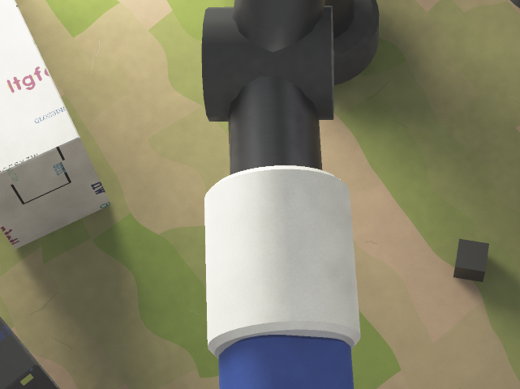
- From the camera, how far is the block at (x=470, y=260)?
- About 735 mm
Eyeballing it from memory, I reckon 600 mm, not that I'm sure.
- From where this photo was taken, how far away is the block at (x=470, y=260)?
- About 735 mm
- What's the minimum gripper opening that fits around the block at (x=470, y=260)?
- About 18 mm
